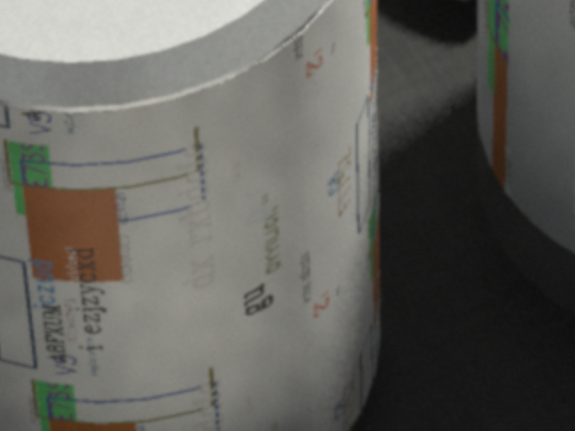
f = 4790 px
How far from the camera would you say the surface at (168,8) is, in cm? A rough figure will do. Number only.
60
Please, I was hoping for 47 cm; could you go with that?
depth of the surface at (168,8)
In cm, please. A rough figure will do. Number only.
60
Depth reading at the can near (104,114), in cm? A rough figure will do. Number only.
60
